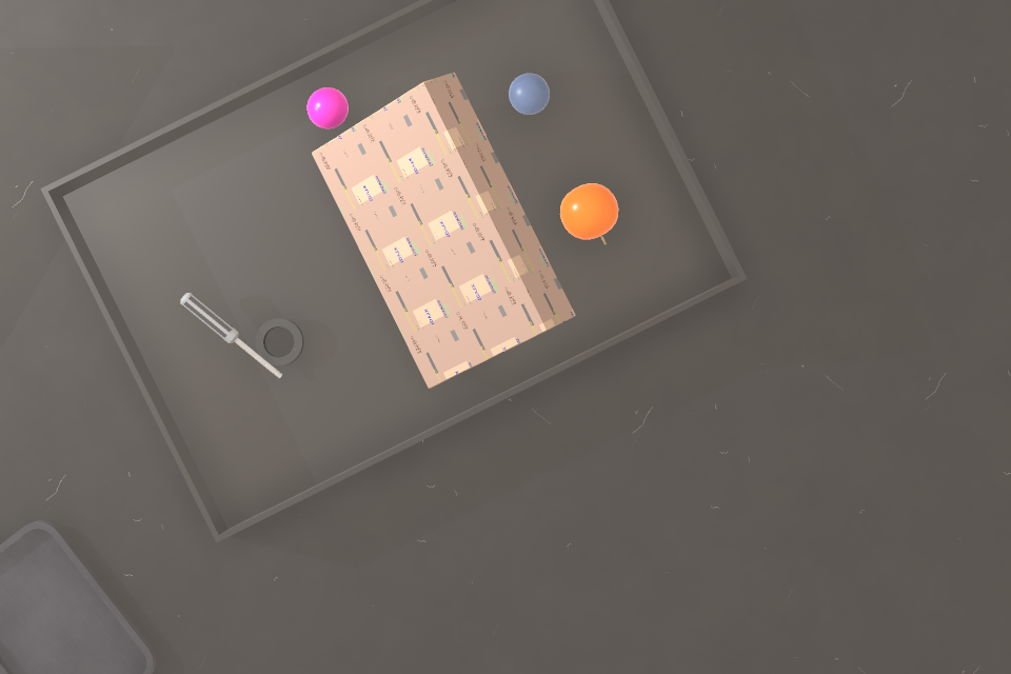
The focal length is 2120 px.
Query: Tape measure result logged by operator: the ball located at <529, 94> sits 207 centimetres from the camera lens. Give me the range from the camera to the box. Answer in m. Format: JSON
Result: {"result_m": 2}
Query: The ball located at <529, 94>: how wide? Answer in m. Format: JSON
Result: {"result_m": 0.04}
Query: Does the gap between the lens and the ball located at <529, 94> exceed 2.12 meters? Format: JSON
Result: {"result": false}
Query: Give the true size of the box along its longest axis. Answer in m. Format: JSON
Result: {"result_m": 0.26}
